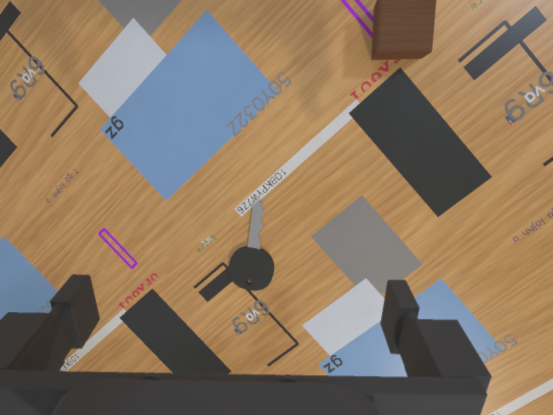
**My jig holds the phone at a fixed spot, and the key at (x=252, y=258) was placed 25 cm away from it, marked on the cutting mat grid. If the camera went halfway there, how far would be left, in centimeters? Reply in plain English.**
That comes to 12.5 cm.

